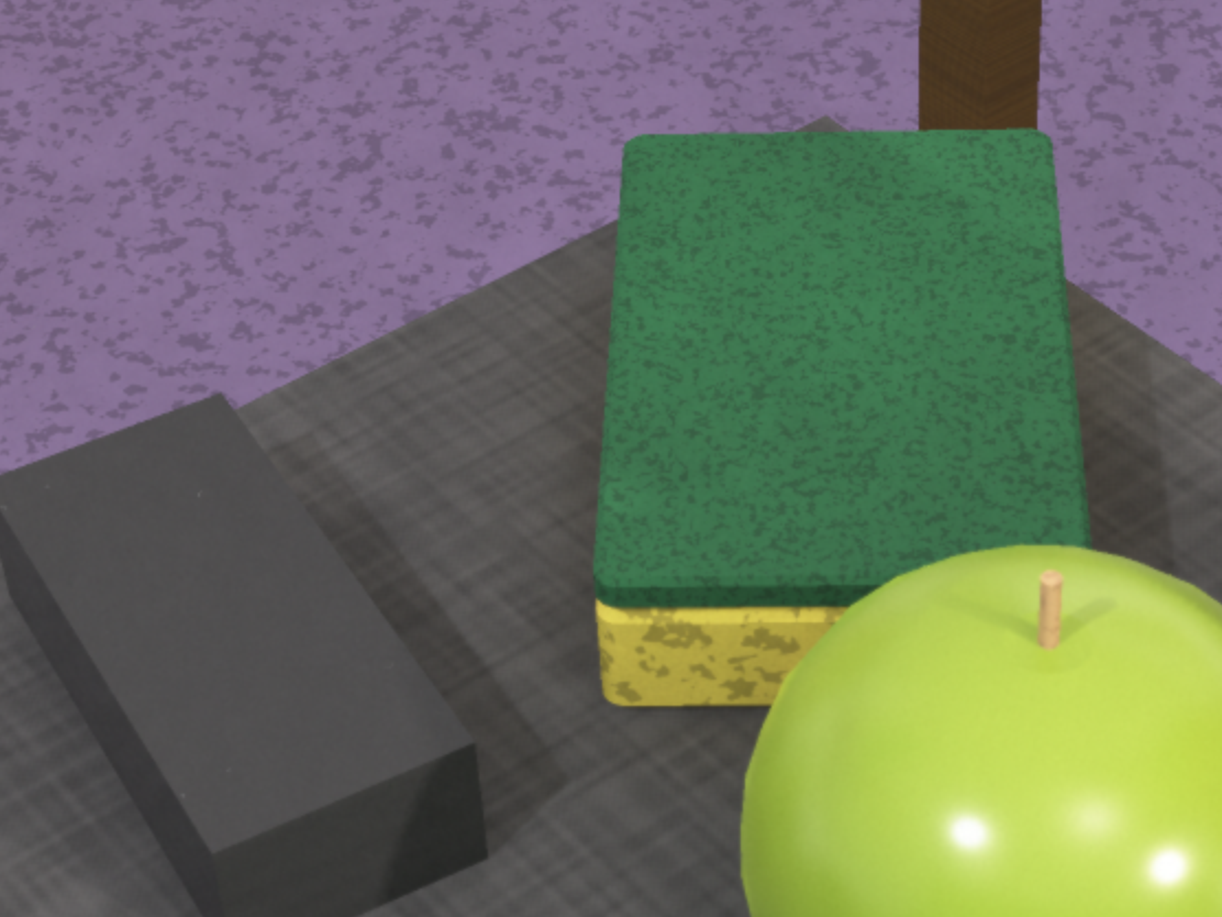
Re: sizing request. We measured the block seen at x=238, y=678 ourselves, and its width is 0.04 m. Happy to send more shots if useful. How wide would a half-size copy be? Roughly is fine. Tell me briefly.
That comes to 0.02 m.
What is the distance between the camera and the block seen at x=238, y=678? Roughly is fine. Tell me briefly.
0.42 m from the camera.
